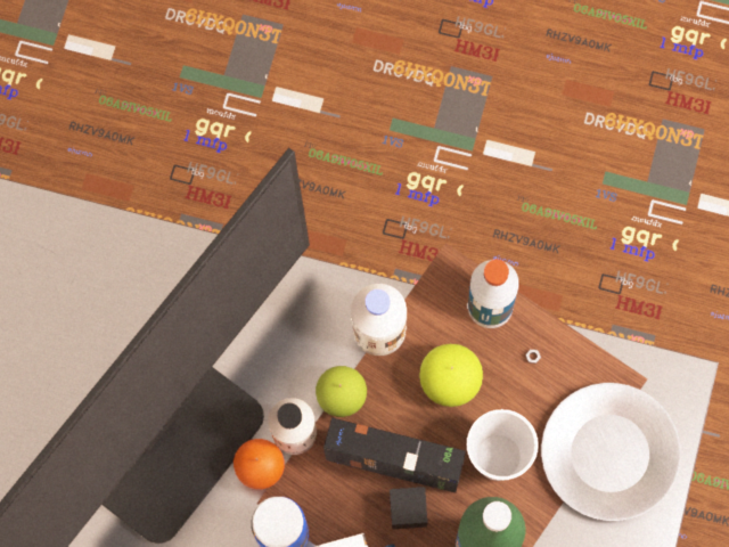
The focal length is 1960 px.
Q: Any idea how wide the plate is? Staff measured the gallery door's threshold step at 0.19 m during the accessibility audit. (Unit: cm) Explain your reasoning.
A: Distance from the camera ≈ 243.8 cm
Edges: (542, 451), (680, 451)
Apparent size = 680 − 542 = 138 px
Actual size = distance from the camera × apparent size / focal length = 243.8 × 138 / 1960 = 17.2 cm
